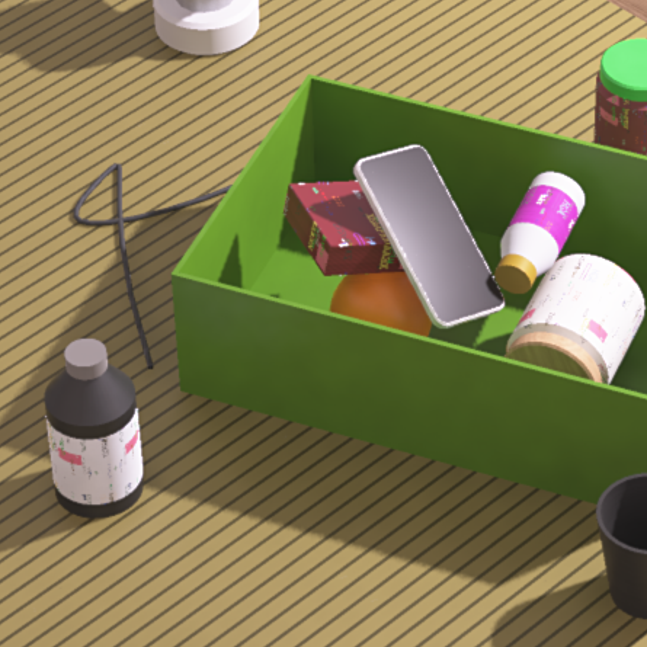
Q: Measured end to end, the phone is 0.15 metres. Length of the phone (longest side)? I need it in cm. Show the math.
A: Real span = 15.0 cm (given)
So the length is 15.0 cm.
